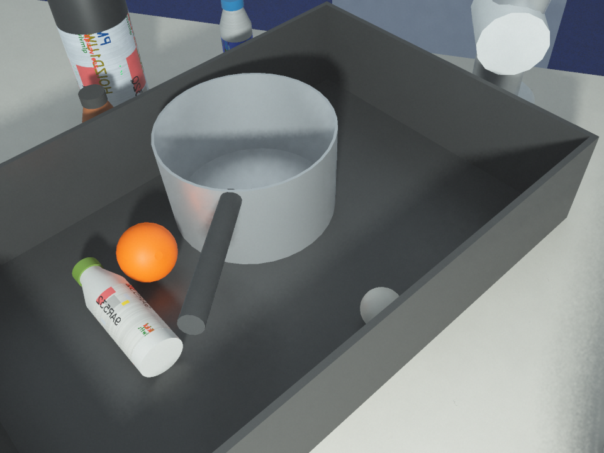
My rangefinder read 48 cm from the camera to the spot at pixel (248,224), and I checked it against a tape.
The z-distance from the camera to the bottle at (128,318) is 44.3 cm.
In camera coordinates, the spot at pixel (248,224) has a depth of 48 cm.
